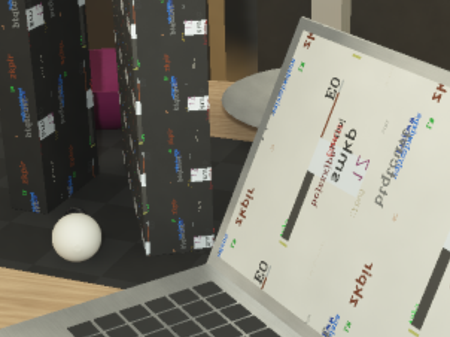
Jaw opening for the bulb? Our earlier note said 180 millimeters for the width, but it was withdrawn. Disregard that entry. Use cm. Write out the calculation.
Depth ≈ 77.8 cm
Opposite edges: (58, 254), (93, 219)
Span in the image = √((93 - 58)² + (254 - 219)²) = 49 px
Focal length ≈ 1030 px
True span = depth · span in the image / focal length = 77.8 · 49 / 1030 = 3.7 cm
